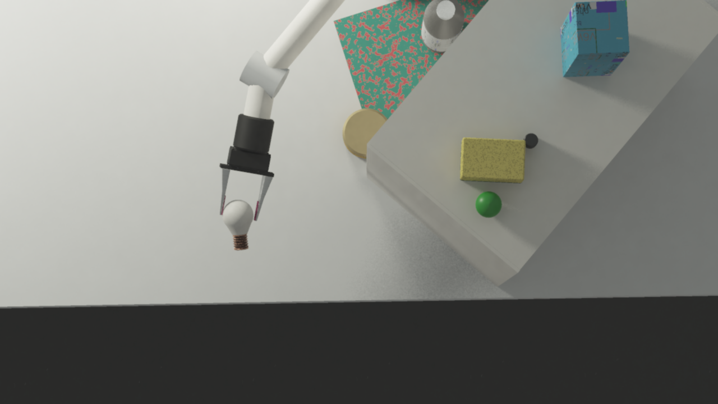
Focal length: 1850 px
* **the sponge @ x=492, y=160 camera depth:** 2.76 m
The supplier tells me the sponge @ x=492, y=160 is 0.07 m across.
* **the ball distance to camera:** 3.01 m
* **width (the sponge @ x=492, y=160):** 0.07 m
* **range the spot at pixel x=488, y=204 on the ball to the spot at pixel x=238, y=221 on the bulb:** 0.54 m
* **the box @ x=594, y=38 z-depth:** 2.86 m
